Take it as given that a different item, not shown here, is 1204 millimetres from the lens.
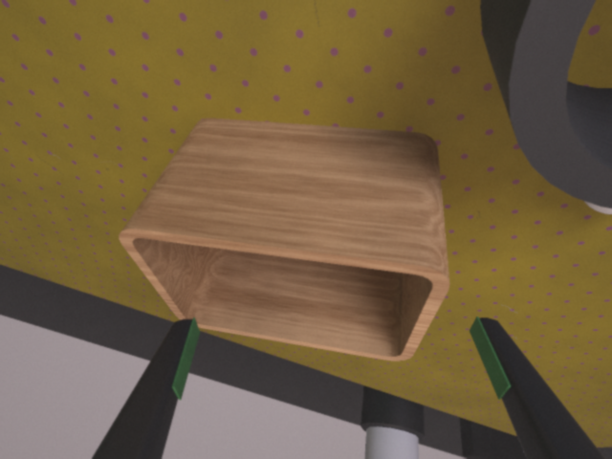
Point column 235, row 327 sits 166 millimetres from the camera.
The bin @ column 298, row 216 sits 112 millimetres from the camera.
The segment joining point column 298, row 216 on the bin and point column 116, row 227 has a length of 184 millimetres.
